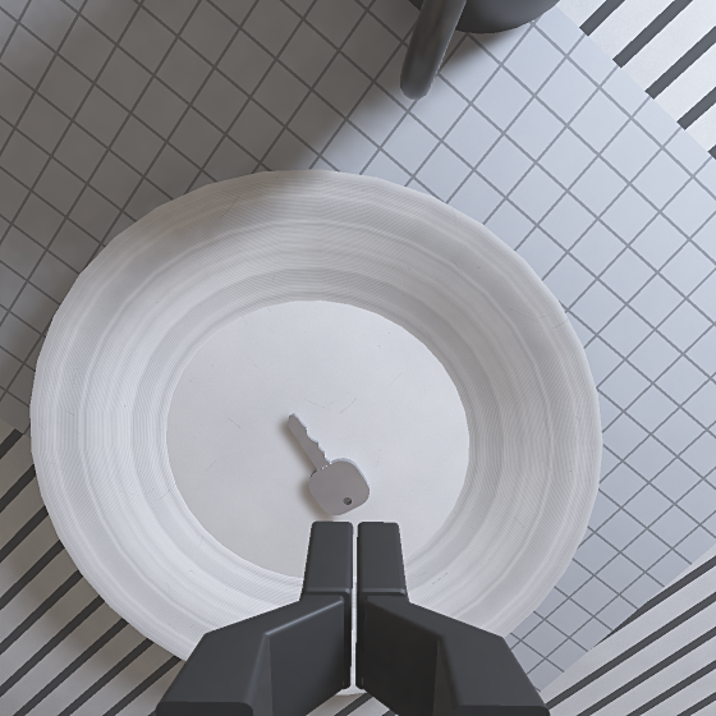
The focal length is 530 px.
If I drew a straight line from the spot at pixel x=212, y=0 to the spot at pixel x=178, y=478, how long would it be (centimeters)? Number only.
20.3
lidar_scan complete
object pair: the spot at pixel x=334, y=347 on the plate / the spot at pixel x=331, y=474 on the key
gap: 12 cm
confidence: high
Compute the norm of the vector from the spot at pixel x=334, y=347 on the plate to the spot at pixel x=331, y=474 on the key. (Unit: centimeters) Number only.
12
